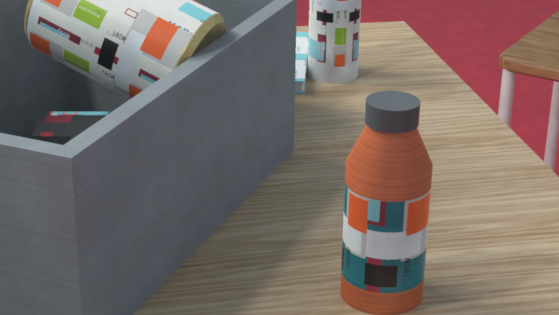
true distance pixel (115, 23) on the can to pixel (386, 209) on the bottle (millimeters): 205
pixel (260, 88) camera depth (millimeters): 773
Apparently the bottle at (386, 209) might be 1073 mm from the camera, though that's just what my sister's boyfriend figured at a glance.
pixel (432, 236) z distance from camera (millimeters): 740
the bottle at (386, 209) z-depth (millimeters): 625
